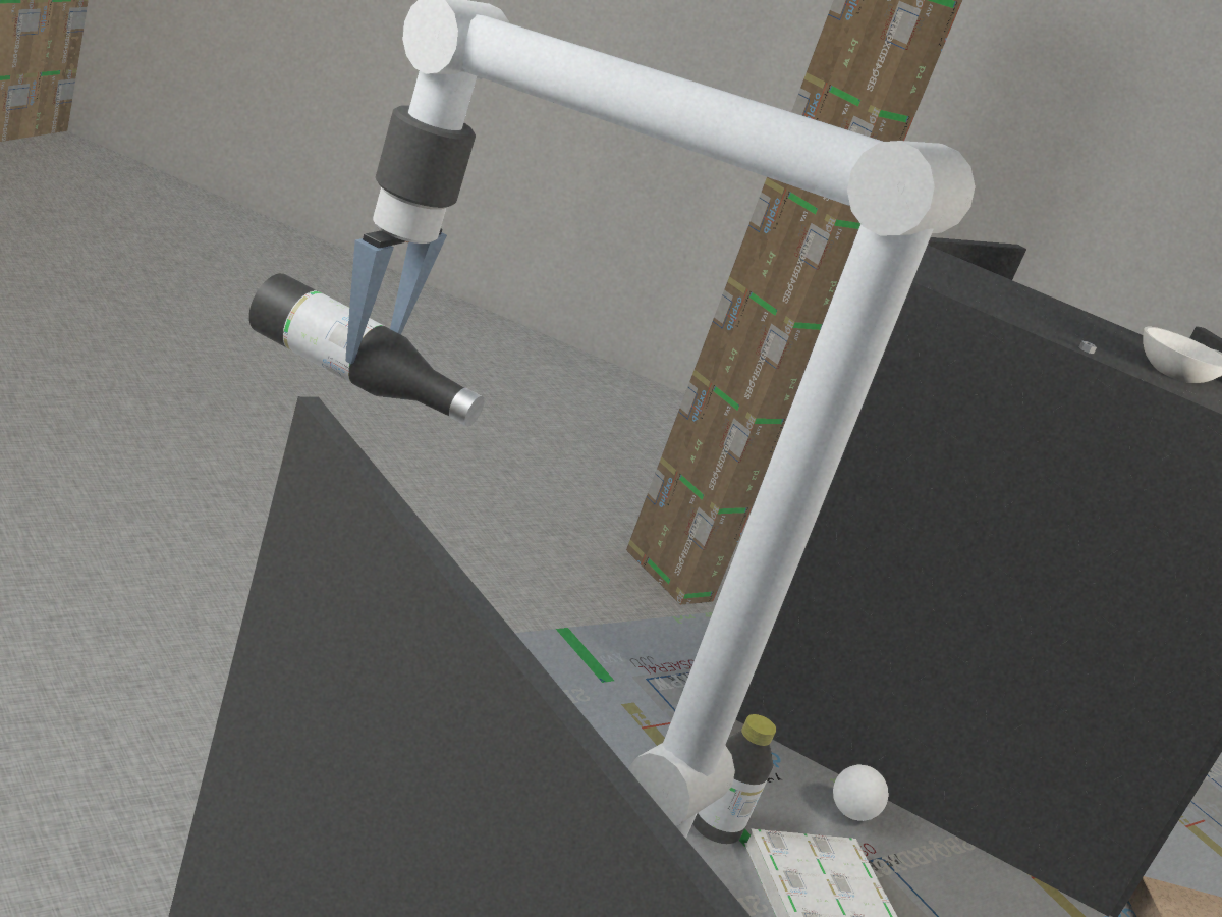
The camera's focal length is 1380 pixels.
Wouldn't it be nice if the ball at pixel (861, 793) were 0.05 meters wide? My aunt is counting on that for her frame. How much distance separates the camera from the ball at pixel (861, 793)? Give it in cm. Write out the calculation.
Real span ≈ 5.6 cm
Opposite edges: (841, 773), (880, 812)
Span in the image = √((880 − 841)² + (812 − 773)²) = 55 px
Distance = focal length × real span ÷ span in the image = 1380 × 5.6 ÷ 55 = 140.5 cm
